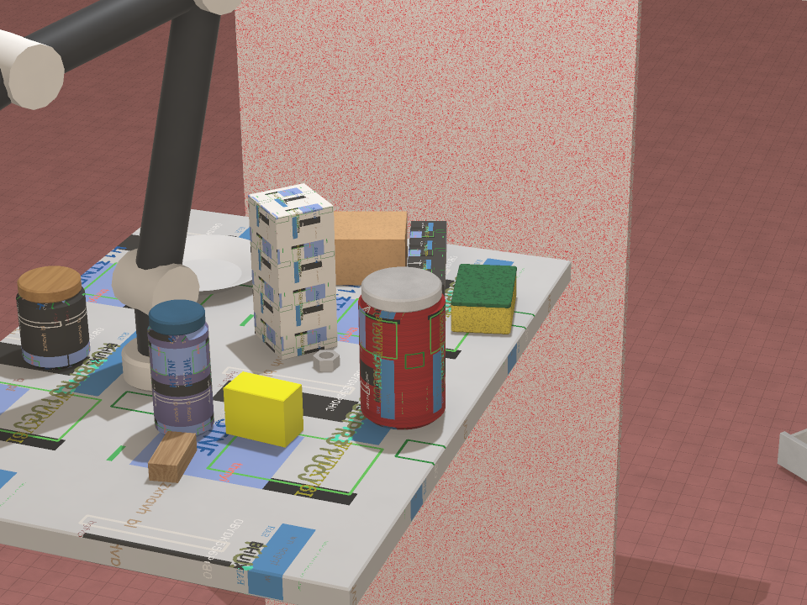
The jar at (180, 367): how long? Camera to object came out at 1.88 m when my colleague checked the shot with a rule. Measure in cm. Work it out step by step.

Distance = 188.0 cm (your figure)
Opposite edges: (175, 300), (185, 432)
Span in the image = √((185 - 175)² + (432 - 300)²) = 132 px
Focal length ≈ 1850 px
Actual span = distance × span in the image / focal length = 188.0 × 132 / 1850 = 13.4 cm
